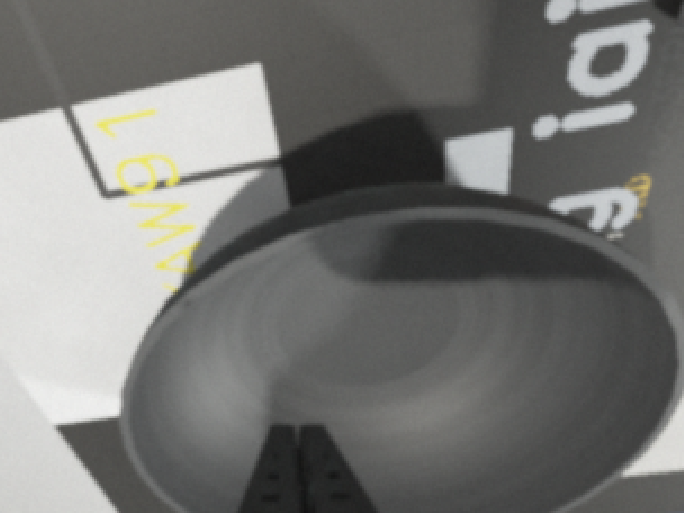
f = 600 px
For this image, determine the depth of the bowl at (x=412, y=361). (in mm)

Depth: 249 mm.

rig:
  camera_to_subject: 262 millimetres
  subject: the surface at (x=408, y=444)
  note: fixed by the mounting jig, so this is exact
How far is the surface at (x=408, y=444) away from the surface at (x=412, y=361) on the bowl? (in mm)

Straight line: 41 mm.

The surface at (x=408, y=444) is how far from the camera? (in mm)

From what you told me, 262 mm.

